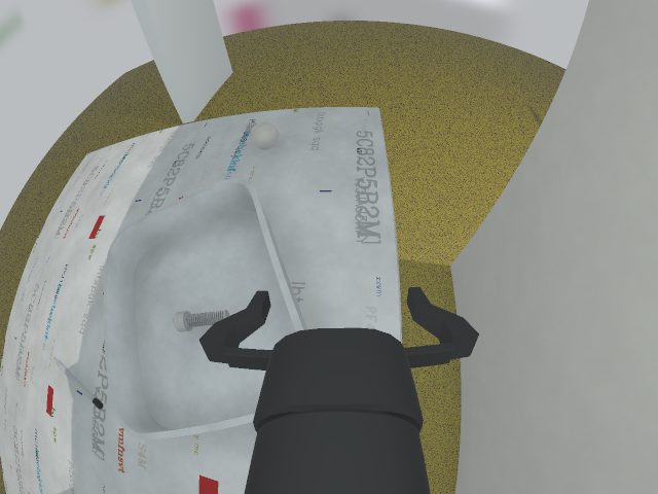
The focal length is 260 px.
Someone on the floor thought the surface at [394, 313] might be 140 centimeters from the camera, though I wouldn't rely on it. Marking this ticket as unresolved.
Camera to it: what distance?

around 21.1 centimeters

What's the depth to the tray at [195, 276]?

around 23.6 centimeters

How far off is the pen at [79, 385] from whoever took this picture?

around 16.7 centimeters

